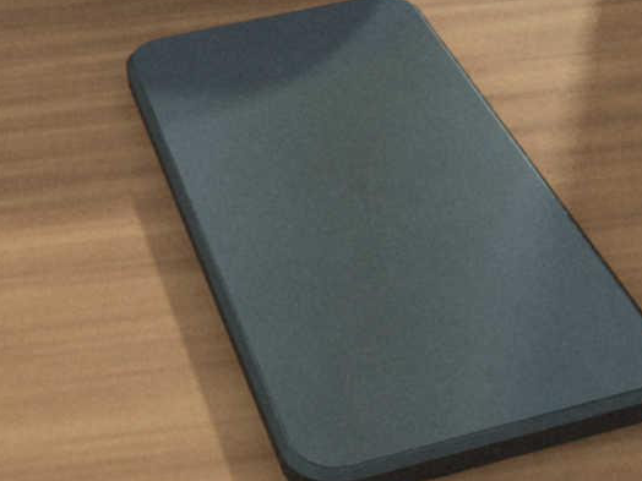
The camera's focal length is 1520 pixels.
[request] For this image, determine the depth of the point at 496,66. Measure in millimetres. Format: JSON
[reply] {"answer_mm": 367}
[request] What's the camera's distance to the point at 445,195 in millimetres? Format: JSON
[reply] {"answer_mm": 314}
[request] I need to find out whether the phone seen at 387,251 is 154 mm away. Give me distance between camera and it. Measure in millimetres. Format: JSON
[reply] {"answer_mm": 301}
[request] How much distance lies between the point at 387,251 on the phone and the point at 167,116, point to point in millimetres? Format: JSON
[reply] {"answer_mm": 70}
